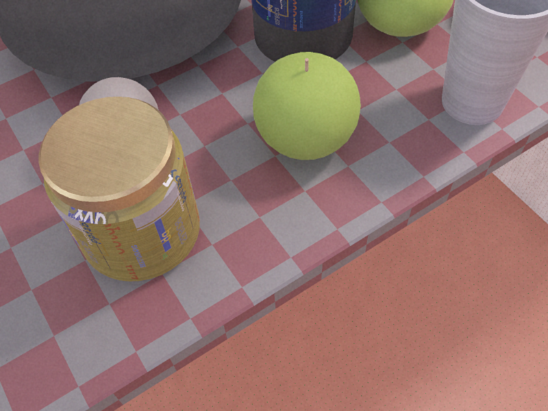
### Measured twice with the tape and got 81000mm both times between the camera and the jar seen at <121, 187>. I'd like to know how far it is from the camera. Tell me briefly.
Roughly 345mm. The 81000mm figure must have the wrong number or unit.

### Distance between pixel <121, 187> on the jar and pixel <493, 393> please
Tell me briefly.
Just about 879mm.

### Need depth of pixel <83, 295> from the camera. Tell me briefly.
420mm, roughly.

